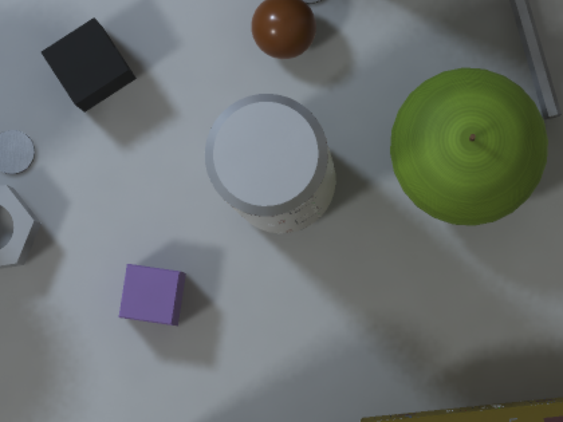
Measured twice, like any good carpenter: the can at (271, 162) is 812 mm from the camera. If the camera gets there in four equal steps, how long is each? 203 mm
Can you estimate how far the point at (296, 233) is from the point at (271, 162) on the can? 132 mm
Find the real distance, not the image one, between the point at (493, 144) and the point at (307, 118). 103 mm
